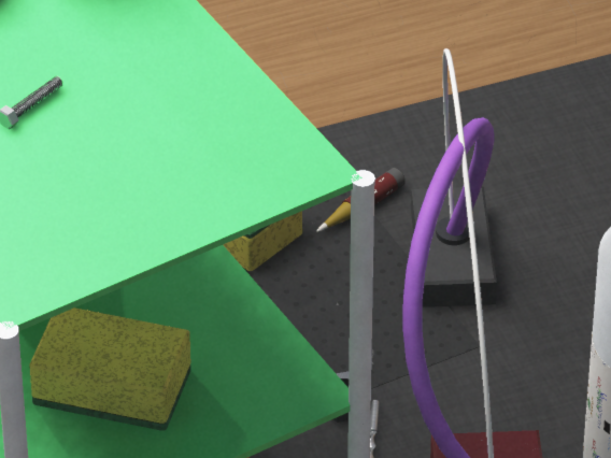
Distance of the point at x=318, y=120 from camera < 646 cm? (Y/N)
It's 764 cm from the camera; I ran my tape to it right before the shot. N
